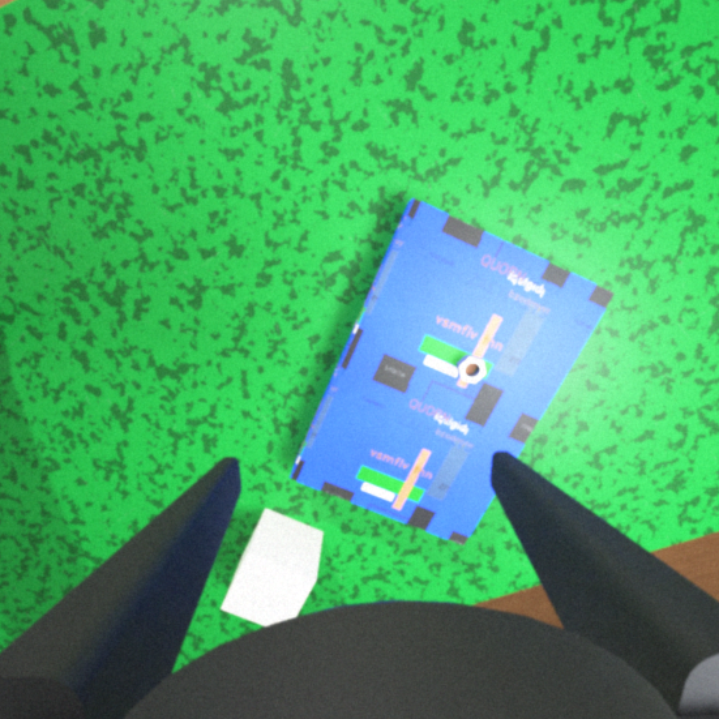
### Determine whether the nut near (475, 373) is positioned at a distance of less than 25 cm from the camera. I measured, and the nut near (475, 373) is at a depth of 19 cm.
yep

